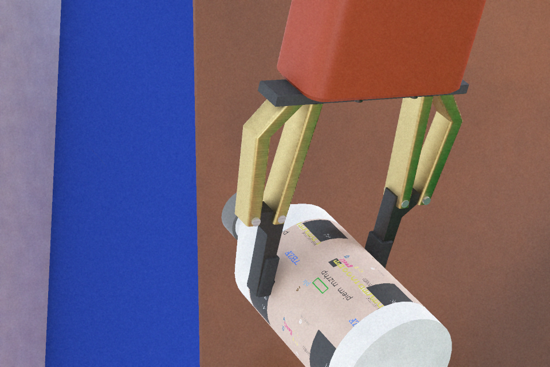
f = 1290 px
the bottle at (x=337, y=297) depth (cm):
64
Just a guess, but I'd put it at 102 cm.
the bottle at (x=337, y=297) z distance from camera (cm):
64
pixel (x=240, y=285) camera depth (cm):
71
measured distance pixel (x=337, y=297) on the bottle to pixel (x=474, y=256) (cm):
24
